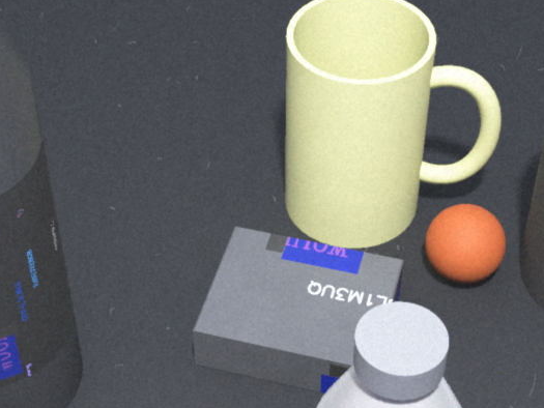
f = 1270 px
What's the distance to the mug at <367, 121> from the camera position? ~59.8 centimetres.
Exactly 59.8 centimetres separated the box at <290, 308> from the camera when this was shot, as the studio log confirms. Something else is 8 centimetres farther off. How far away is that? 67.8 centimetres.
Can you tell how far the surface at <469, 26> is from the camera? ~79.2 centimetres.
